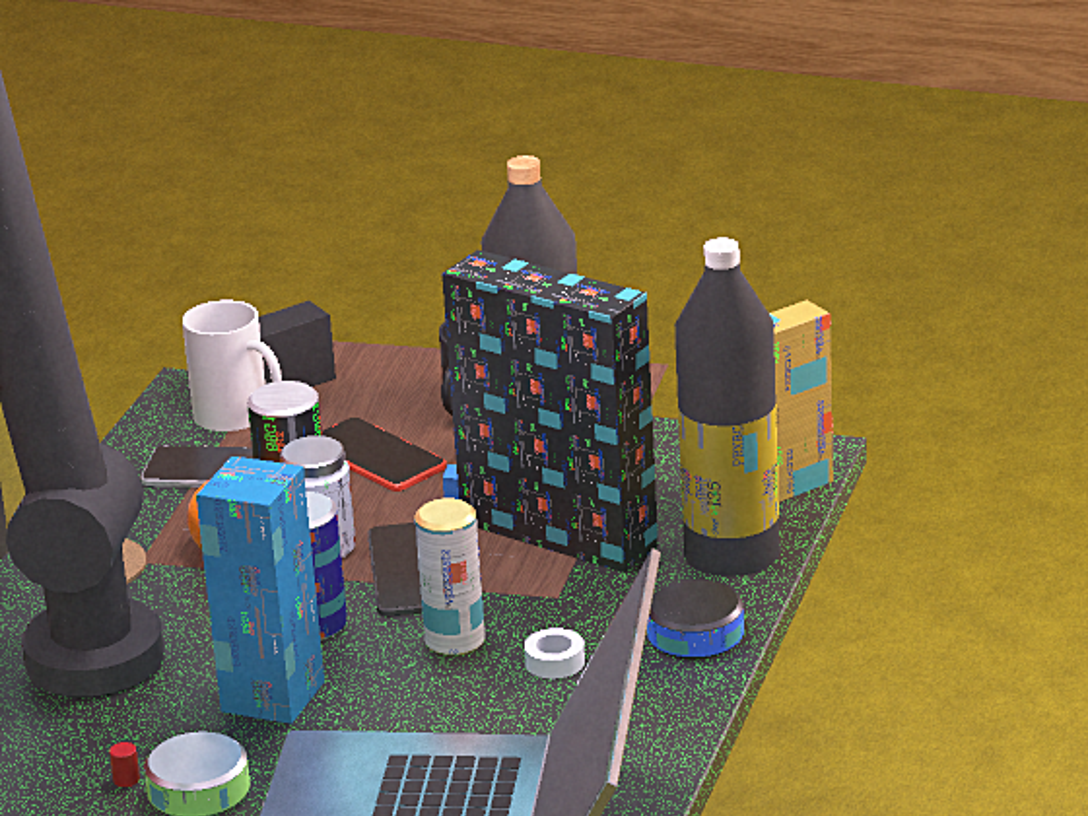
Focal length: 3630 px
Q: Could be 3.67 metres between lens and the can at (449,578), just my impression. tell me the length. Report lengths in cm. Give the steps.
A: Depth ≈ 316.2 cm
Edges: (444, 499), (455, 656)
Size in the image = √((455 - 444)² + (656 - 499)²) = 157 px
Physical size = depth × size in the image / focal length = 316.2 × 157 / 3630 = 13.7 cm
